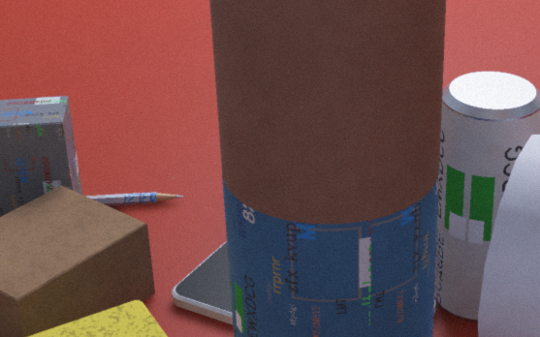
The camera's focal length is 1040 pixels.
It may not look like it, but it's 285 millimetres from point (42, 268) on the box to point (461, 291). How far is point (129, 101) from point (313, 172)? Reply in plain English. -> I get 623 millimetres.
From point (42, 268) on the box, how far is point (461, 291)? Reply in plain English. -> 285 millimetres, going by the figure you gave.
